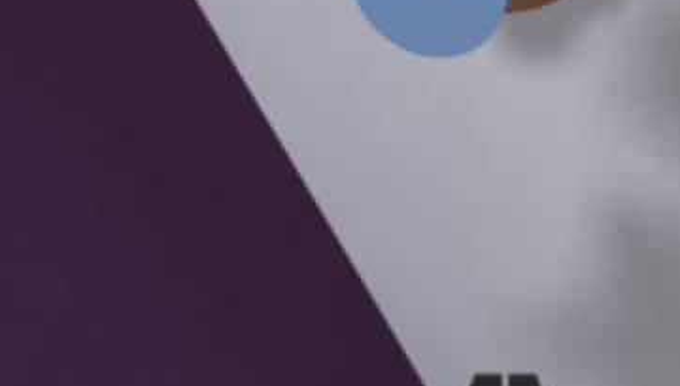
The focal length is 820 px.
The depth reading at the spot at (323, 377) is 57cm.
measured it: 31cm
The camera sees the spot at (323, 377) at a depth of 31cm.
